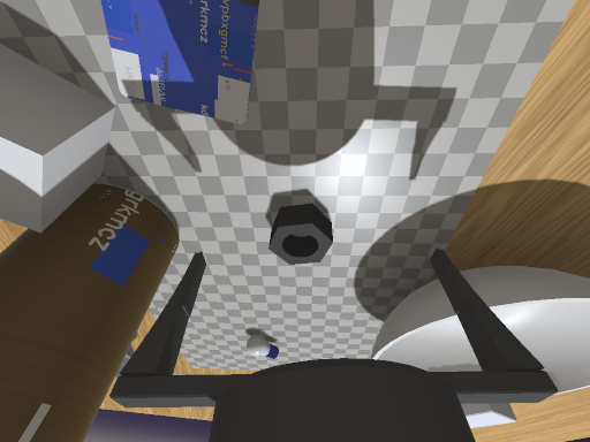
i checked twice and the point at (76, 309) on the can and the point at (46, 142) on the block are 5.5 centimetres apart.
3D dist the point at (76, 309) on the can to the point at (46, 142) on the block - 5.5 centimetres
